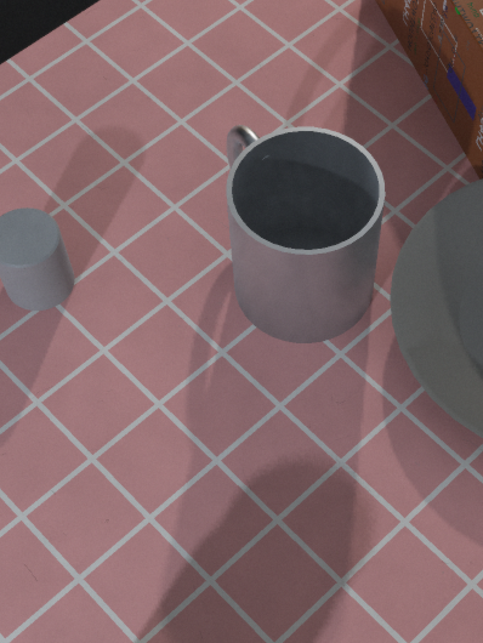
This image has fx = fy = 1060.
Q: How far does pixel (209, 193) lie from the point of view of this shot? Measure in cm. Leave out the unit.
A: 68.6
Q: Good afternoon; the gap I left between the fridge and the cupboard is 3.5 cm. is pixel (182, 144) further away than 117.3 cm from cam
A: nope
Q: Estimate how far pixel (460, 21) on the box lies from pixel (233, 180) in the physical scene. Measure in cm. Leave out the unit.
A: 18.1
